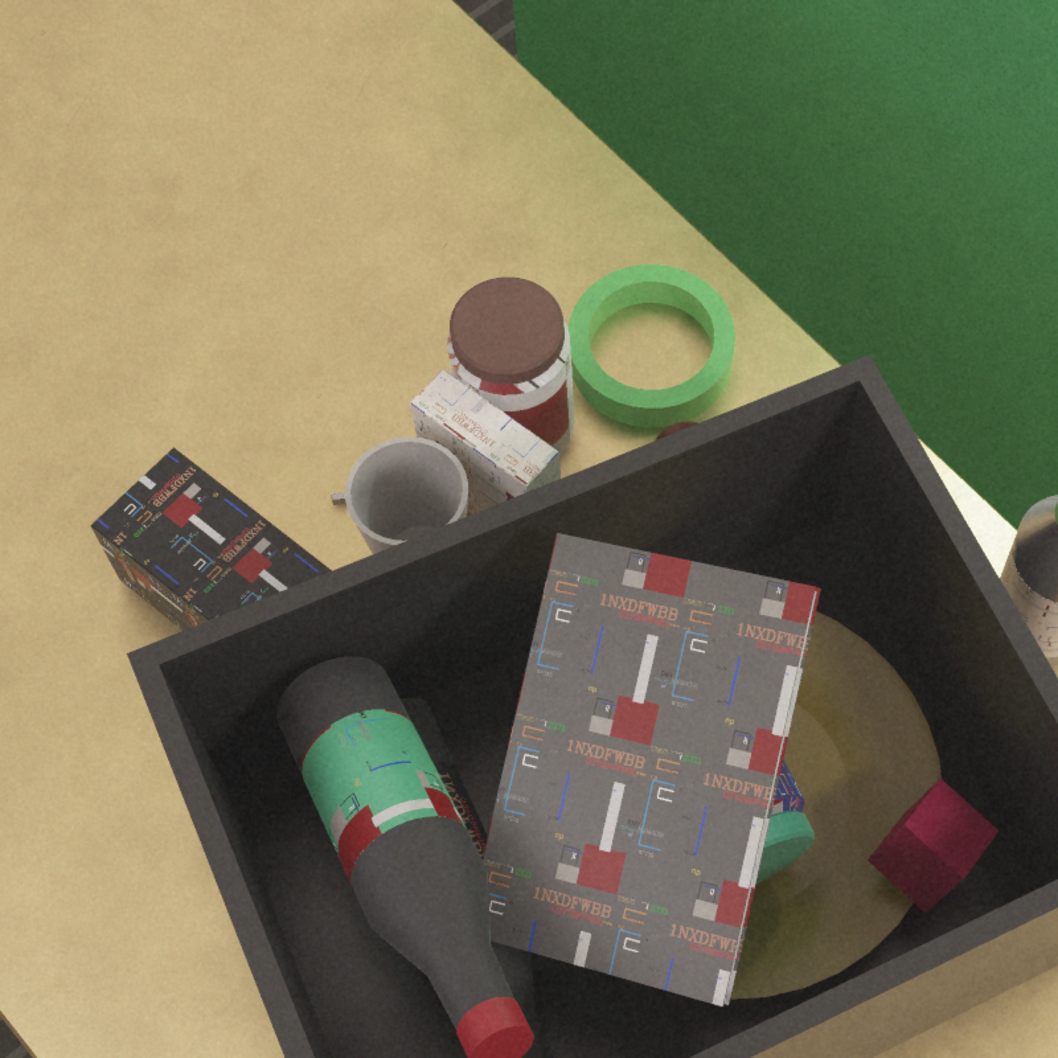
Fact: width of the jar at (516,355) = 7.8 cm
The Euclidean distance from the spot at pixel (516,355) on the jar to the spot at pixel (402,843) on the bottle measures 29.4 cm.
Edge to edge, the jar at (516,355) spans 7.8 cm.
